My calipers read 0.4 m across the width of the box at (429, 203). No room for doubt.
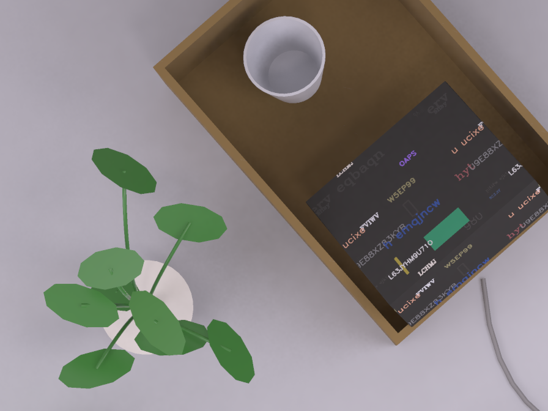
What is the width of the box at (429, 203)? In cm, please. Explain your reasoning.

Physical span = 40.0 cm, as given
Answer: 40.0 cm
